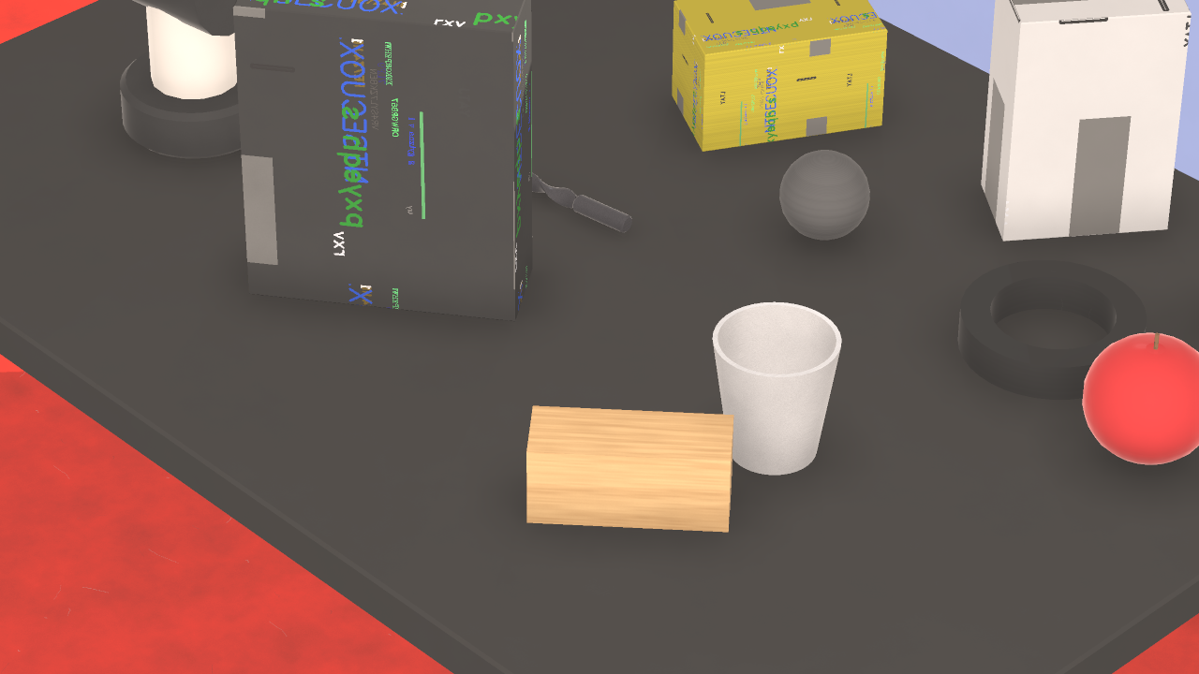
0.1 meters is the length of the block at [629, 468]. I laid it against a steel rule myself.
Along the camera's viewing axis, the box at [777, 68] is 2.2 meters out.
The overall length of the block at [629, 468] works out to 0.1 meters.
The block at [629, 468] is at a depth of 1.9 meters.
